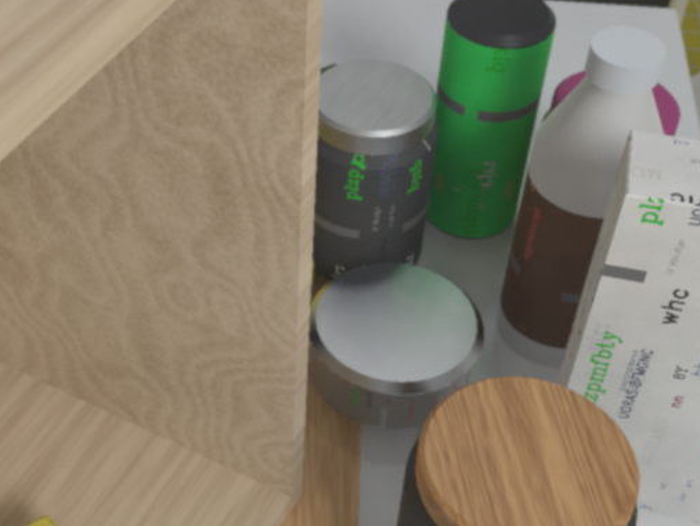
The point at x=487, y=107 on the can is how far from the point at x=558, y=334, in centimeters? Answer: 11.8 cm
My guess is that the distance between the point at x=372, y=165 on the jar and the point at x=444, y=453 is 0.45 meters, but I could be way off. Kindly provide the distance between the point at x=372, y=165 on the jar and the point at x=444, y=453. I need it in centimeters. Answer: 18.6 cm
